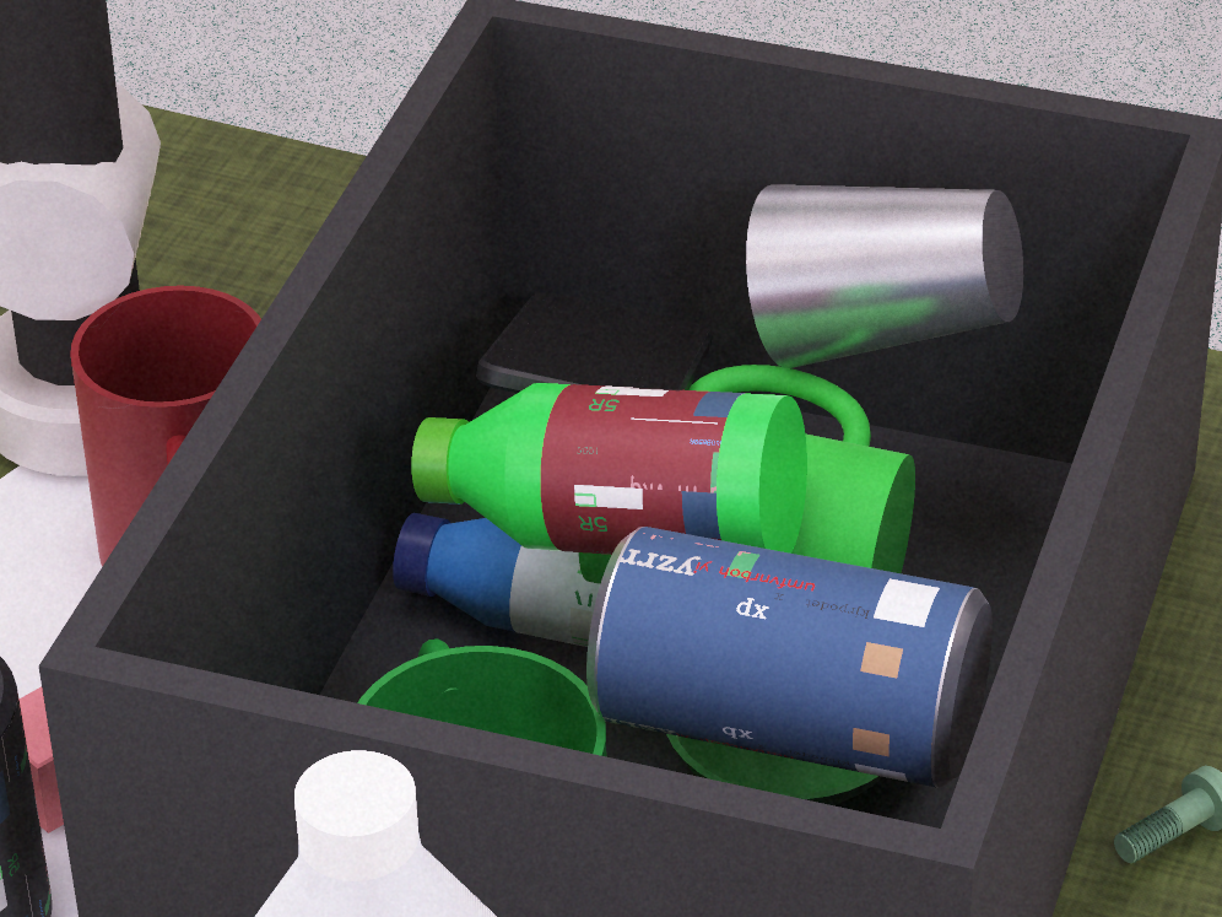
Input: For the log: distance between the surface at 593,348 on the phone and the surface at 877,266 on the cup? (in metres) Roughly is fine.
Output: The direct distance between the surface at 593,348 on the phone and the surface at 877,266 on the cup works out to 0.1 m.
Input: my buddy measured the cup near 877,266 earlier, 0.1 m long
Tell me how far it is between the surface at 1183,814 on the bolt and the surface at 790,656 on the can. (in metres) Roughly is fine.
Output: The surface at 1183,814 on the bolt and the surface at 790,656 on the can are 0.2 m apart.
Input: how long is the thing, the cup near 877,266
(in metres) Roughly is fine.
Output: The span of the cup near 877,266 along its longest direction is 0.1 m.
